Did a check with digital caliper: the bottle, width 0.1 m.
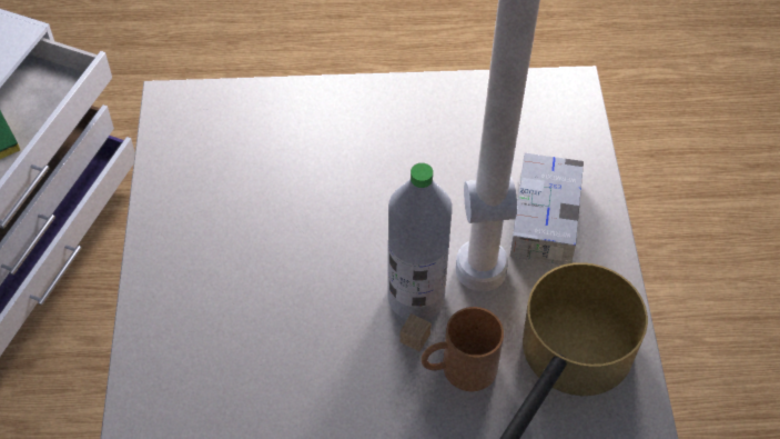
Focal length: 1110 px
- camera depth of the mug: 1.97 m
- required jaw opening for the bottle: 0.1 m
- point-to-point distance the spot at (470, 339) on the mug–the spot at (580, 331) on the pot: 0.2 m
